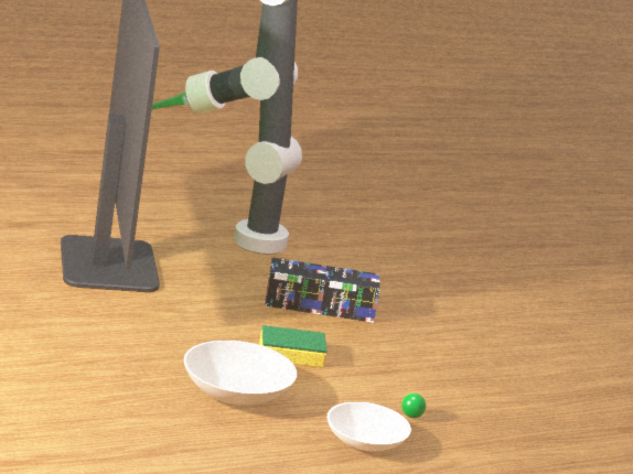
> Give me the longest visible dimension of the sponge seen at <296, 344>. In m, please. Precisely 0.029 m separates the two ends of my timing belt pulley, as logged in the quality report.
0.11
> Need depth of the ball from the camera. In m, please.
2.46
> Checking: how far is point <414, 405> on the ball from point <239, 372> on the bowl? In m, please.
0.29
